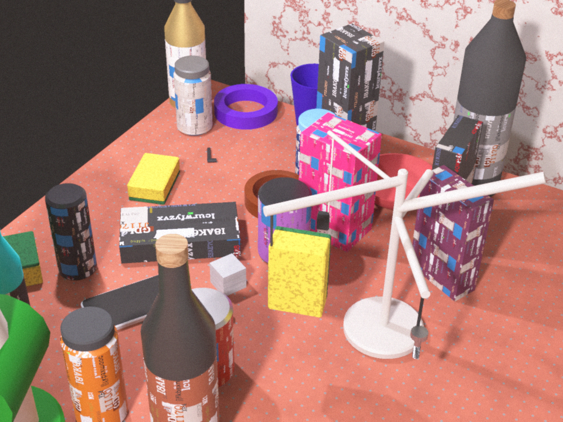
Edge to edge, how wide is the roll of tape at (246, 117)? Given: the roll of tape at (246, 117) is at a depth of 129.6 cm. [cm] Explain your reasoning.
Distance from the camera ≈ 129.6 cm, as given
Endpoints: (214, 106), (277, 106)
Size in pixels = 277 - 214 = 63 px
Focal length ≈ 890 px
Physical size = distance from the camera * size in pixels / focal length = 129.6 * 63 / 890 = 9.2 cm
